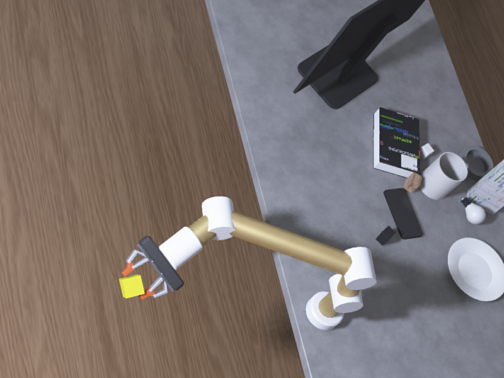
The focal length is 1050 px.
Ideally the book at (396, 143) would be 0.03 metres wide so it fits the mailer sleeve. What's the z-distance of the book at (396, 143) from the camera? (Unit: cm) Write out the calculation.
True size ~ 13.5 cm
Edge pixels: (373, 142), (419, 142)
Apparent size = 419 - 373 = 46 px
Depth = focal length * true size / apparent size = 1050 * 13.5 / 46 = 308.2 cm
